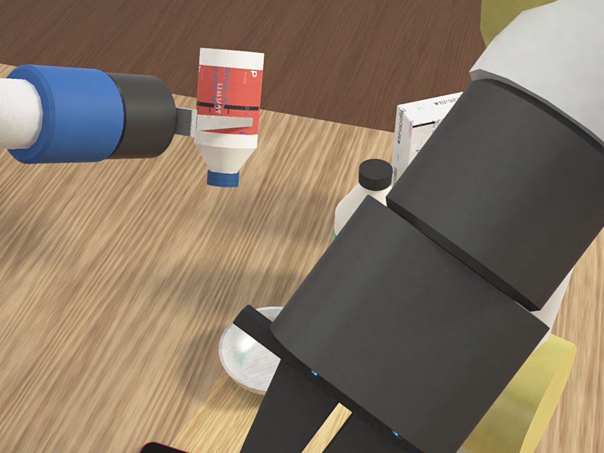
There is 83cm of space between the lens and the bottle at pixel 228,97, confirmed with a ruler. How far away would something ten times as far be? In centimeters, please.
830
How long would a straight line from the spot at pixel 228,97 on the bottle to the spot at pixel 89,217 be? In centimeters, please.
28.4
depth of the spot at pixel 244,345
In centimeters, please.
88.1
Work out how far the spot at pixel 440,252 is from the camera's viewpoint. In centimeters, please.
30.5
